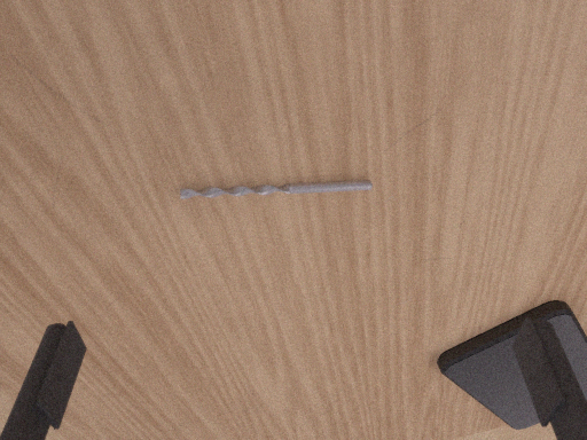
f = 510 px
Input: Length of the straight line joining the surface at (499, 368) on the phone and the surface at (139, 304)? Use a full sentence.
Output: Taking depth into account, the surface at (499, 368) on the phone and the surface at (139, 304) are 195 mm apart.
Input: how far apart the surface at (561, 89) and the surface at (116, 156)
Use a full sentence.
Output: The segment joining the surface at (561, 89) and the surface at (116, 156) has a length of 134 mm.
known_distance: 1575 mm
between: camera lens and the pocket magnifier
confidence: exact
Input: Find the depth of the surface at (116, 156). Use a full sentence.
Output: The surface at (116, 156) is at a depth of 143 mm.
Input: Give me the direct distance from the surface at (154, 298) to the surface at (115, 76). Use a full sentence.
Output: The segment joining the surface at (154, 298) and the surface at (115, 76) has a length of 92 mm.
